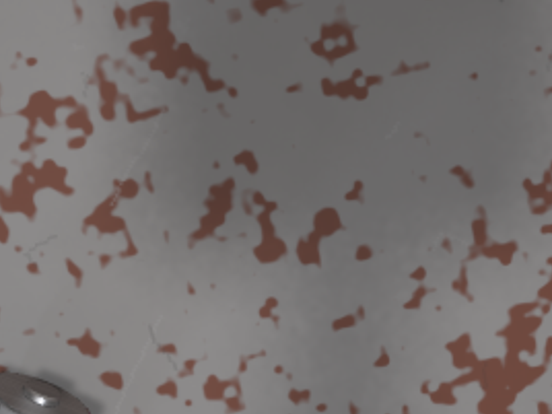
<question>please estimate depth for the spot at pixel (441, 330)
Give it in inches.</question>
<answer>Roughly 5.4 inches</answer>
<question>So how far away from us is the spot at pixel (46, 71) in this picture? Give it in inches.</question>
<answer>Roughly 5 inches</answer>
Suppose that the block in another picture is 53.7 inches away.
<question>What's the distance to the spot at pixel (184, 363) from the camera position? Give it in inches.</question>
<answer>Roughly 5.3 inches</answer>
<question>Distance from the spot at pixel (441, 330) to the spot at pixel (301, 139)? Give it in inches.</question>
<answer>Roughly 1.3 inches</answer>
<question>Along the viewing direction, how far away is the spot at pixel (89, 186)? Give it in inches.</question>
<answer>Roughly 5.1 inches</answer>
